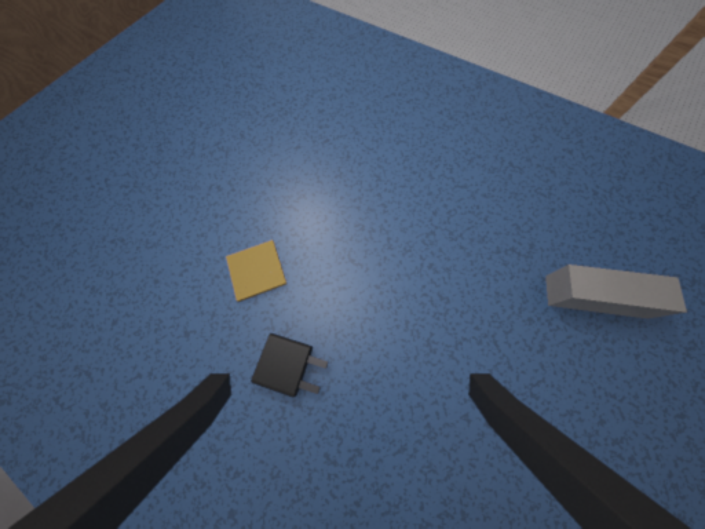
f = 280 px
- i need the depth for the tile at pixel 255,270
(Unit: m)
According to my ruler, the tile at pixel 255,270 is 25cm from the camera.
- 0.25 m
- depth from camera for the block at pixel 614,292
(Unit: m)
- roughly 0.207 m
